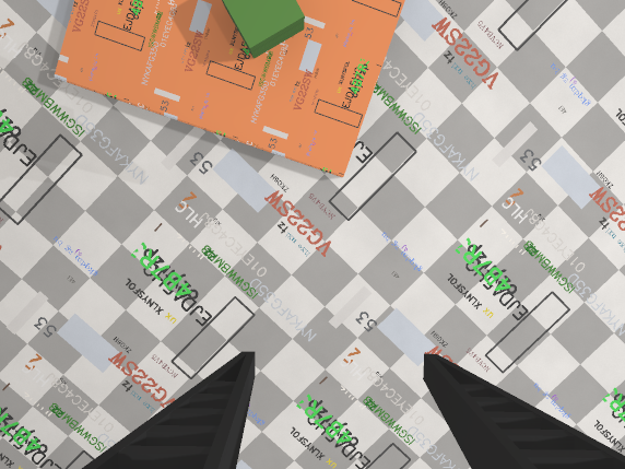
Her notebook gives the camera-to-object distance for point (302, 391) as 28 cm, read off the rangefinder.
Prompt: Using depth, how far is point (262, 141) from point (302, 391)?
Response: 15 cm

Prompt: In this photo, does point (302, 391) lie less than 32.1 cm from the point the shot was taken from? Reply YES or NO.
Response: YES

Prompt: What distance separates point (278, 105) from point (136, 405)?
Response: 19.5 cm

